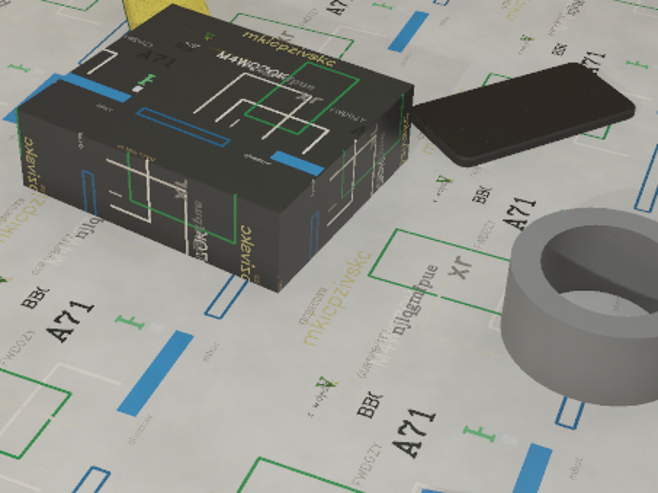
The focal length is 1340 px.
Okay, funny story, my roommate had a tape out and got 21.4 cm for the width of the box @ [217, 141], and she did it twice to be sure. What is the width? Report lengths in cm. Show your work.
Real size = 21.4 cm (from the question)
No estimate is needed, so the answer is 21.4 cm.
